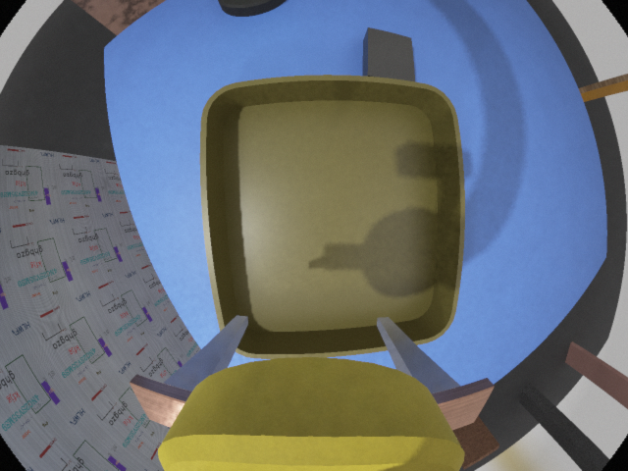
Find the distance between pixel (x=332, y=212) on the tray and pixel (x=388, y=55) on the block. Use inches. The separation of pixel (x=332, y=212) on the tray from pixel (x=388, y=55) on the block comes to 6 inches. 6 inches
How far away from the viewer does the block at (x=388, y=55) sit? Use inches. 6 inches
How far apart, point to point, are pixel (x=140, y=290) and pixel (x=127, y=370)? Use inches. 8 inches
